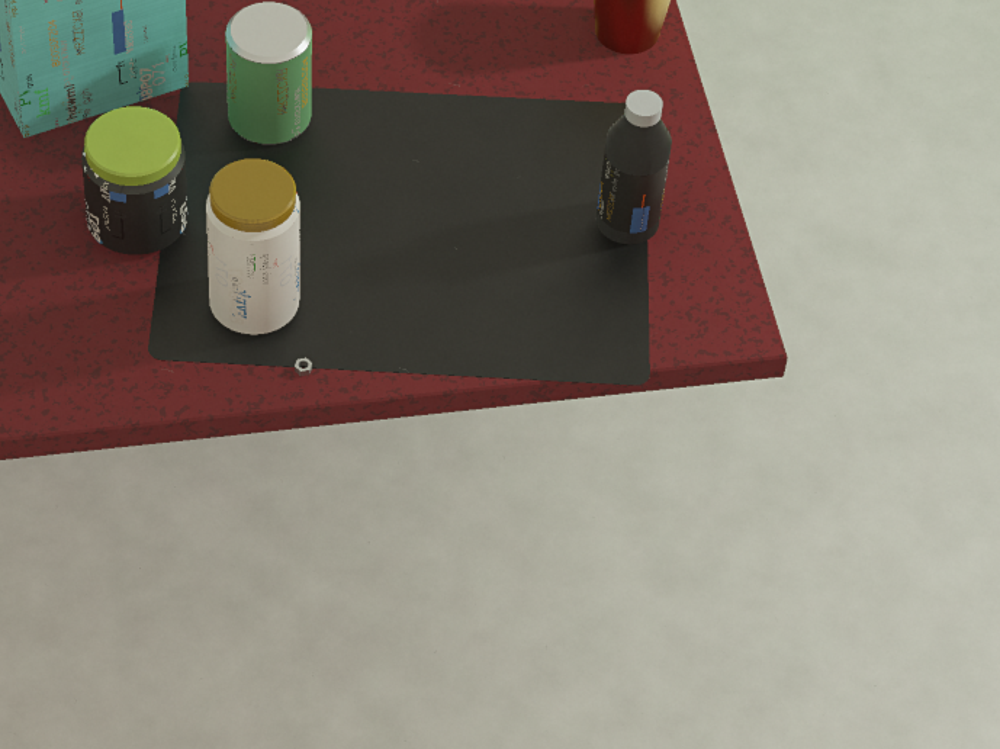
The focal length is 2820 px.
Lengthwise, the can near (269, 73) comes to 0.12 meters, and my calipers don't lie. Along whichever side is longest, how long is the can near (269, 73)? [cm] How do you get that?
Actual size = 12.0 cm (given)
No estimate is needed, so the answer is 12.0 cm.
